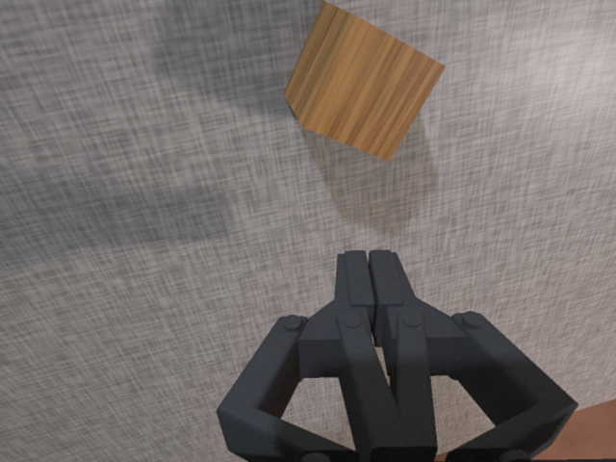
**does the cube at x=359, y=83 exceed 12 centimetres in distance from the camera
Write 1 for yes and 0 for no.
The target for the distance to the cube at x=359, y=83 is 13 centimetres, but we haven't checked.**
0

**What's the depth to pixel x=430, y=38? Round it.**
approx. 13 centimetres

